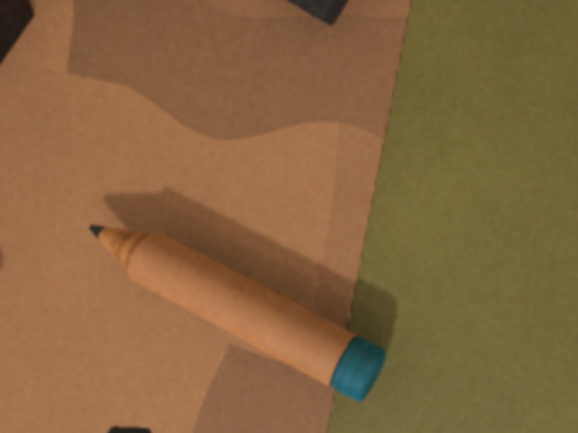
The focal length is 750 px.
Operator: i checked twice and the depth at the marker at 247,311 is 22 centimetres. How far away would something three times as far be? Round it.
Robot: 66 centimetres
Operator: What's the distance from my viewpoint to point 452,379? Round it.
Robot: 22 centimetres
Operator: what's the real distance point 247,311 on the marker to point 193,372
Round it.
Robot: 4 centimetres
